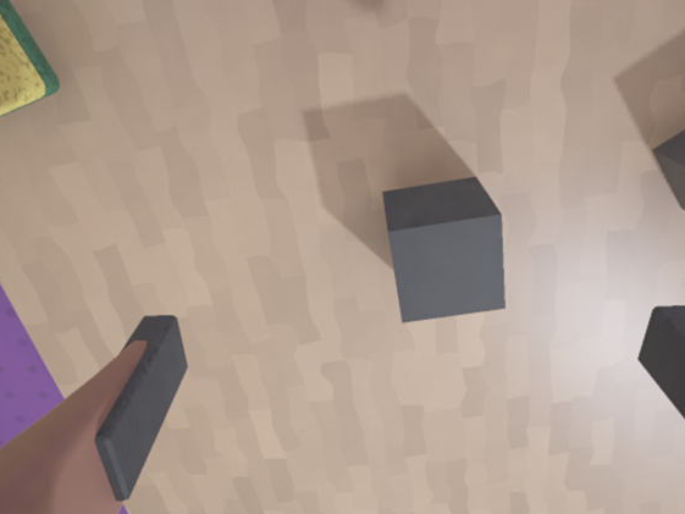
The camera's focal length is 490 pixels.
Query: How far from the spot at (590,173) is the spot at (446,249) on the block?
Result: Around 5.6 cm
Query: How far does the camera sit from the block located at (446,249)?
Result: Around 12.5 cm
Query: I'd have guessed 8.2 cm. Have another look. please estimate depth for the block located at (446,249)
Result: Around 12.5 cm
